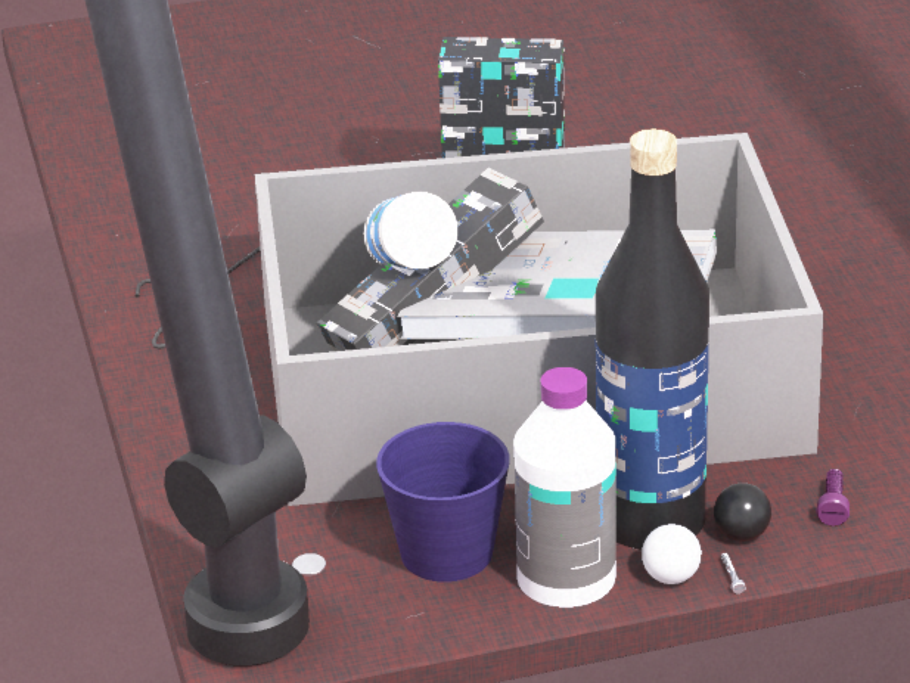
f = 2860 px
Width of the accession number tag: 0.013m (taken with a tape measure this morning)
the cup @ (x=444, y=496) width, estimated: 0.08m.
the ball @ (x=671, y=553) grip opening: 0.04m.
